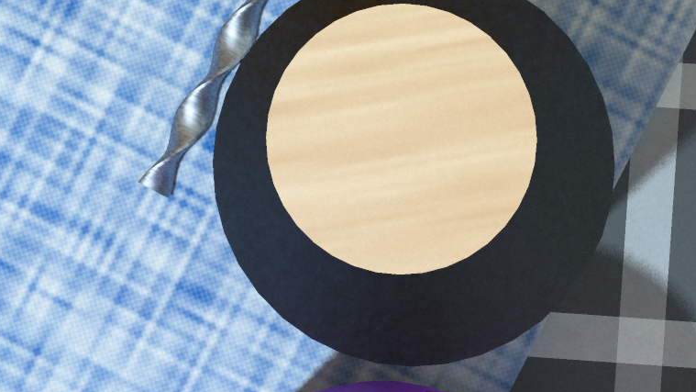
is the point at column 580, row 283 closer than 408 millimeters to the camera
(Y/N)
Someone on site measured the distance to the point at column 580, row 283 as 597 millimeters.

N

